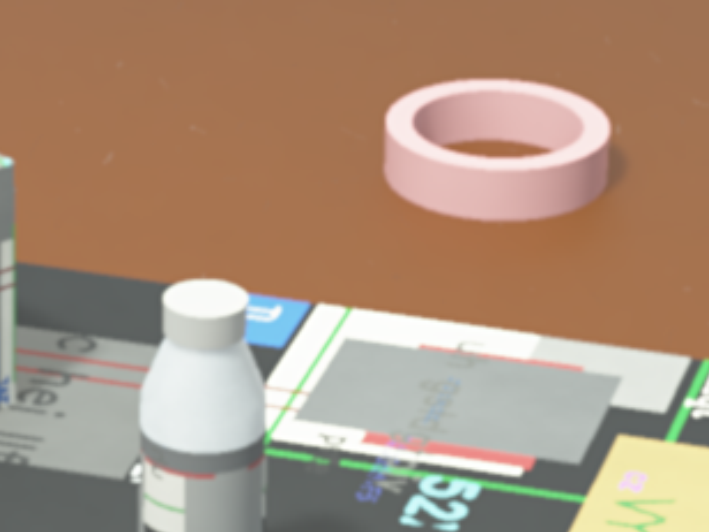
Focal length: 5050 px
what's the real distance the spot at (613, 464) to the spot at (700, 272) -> 0.19 metres.
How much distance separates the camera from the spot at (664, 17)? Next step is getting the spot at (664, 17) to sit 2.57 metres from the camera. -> 2.4 metres.
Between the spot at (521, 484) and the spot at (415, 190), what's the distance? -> 0.27 metres.
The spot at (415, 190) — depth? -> 2.2 metres.
